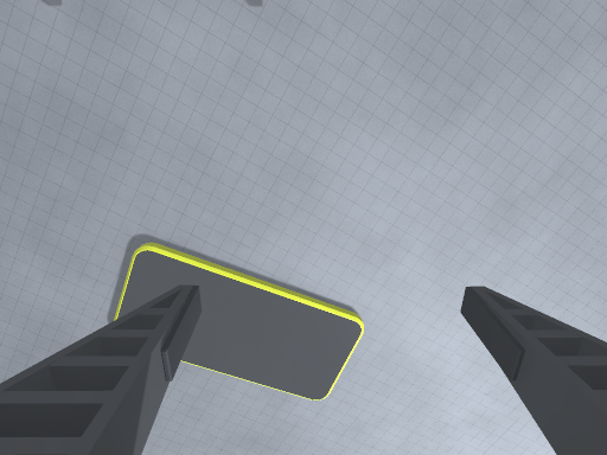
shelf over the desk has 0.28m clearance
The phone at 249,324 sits 0.21m from the camera.
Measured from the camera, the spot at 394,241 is 0.21m away.
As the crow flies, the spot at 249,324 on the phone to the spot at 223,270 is 0.04m.
